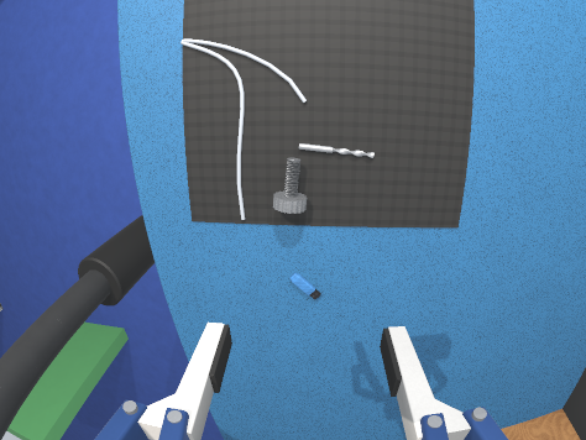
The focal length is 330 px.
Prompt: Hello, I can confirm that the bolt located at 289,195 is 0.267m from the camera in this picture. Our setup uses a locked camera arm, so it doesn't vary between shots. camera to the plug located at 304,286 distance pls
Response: That's 0.313m.

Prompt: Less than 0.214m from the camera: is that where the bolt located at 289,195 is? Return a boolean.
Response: false

